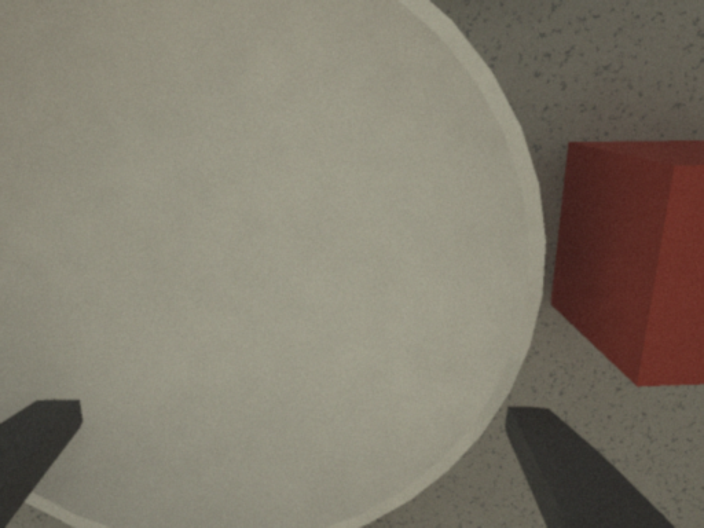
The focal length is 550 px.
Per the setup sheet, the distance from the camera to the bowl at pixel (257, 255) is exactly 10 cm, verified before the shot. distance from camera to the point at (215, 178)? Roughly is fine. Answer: The depth is 10 cm.
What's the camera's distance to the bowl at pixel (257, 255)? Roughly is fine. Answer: According to the information above, 10 cm.
